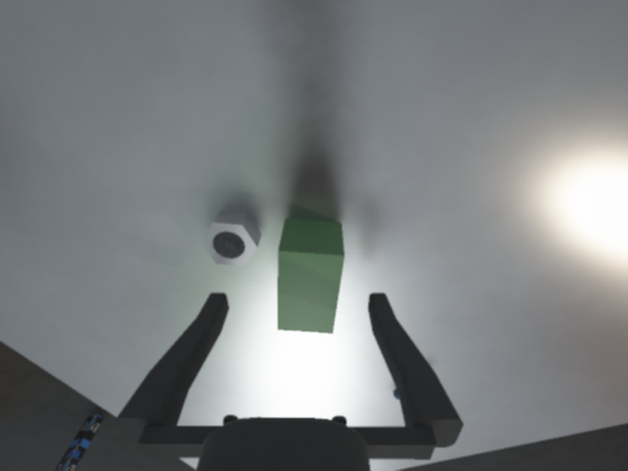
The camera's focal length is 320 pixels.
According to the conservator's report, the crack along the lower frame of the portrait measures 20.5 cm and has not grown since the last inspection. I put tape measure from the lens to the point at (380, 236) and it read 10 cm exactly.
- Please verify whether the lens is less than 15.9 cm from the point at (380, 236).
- yep
